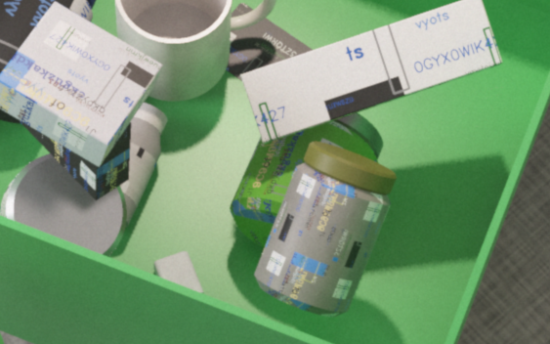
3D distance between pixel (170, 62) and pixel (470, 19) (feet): 0.7
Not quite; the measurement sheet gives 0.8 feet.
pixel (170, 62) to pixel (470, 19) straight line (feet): 0.8
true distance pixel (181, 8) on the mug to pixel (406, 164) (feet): 0.7
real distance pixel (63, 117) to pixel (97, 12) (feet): 0.9
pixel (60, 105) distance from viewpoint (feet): 5.1
